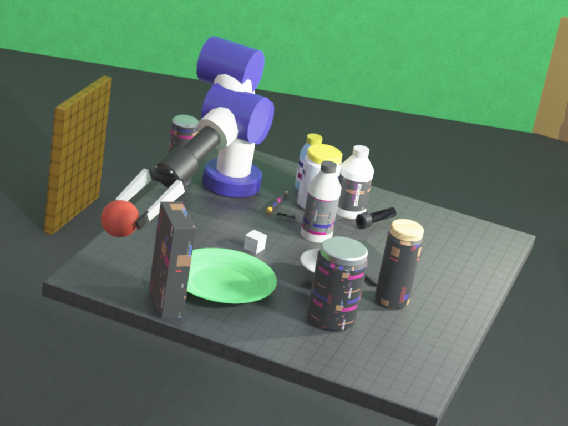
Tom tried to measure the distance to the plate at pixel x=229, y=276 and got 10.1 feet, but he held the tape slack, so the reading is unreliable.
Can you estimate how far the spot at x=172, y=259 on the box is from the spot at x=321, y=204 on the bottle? 1.4 feet
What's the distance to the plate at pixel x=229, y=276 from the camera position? 8.7 feet
